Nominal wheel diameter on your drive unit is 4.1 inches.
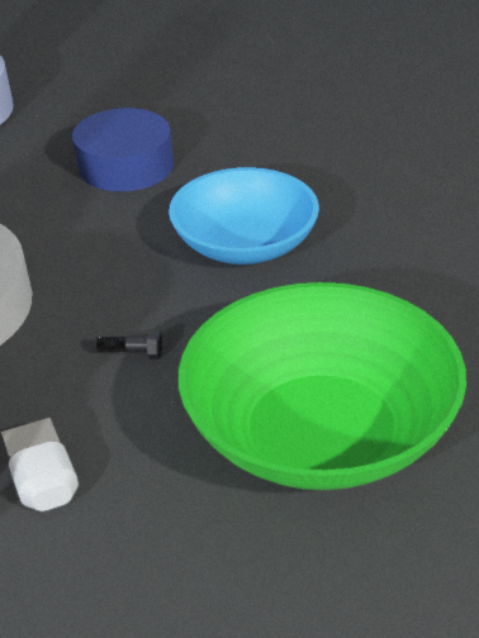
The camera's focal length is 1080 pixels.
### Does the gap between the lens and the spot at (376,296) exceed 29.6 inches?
No.

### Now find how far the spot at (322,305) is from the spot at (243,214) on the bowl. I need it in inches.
Roughly 4.8 inches.

